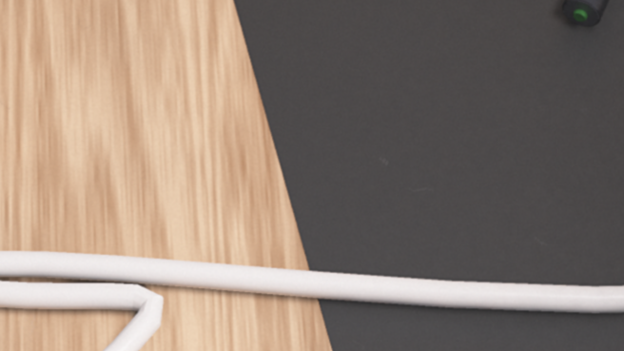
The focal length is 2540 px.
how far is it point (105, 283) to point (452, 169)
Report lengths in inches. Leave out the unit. 3.6
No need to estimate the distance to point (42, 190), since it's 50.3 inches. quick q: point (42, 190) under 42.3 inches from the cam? No.
